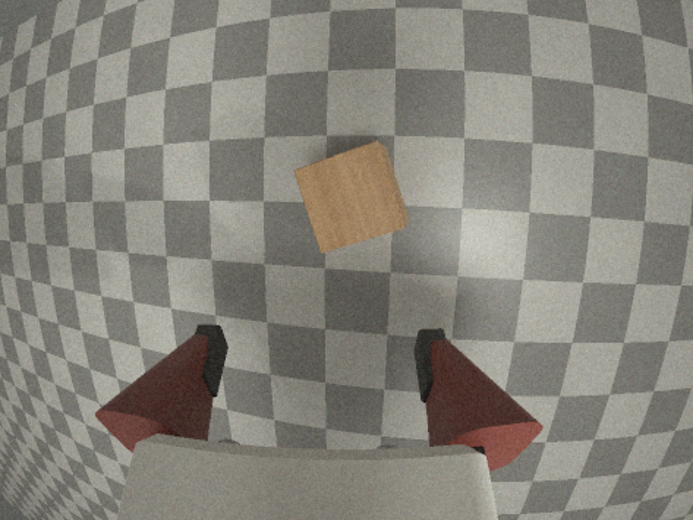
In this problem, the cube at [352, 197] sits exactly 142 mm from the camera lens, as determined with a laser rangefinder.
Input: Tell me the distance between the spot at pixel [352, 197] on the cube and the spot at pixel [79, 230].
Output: I get 199 mm.
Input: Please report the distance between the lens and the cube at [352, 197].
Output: The answer is 142 mm.
